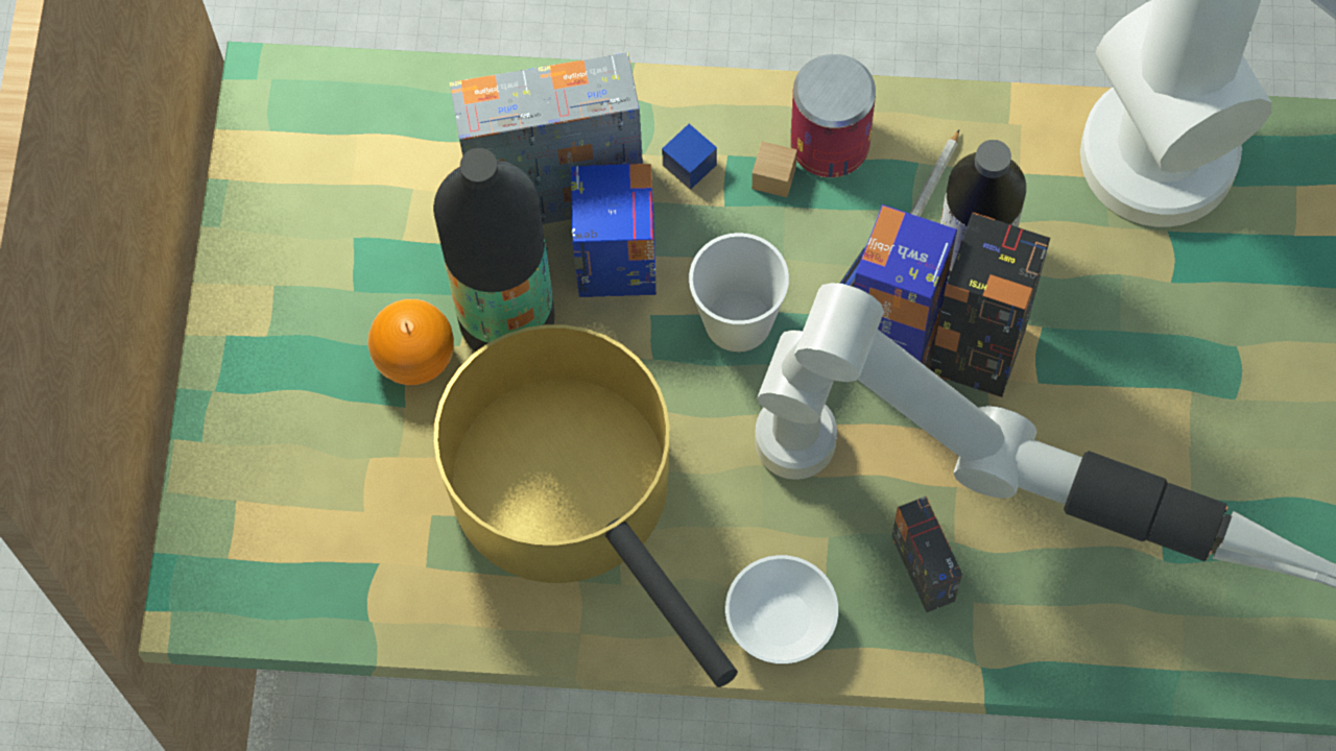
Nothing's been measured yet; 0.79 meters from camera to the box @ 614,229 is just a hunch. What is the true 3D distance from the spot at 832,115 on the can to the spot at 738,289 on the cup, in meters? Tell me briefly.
Somewhere around 0.18 meters.
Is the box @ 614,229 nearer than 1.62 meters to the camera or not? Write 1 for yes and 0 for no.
0
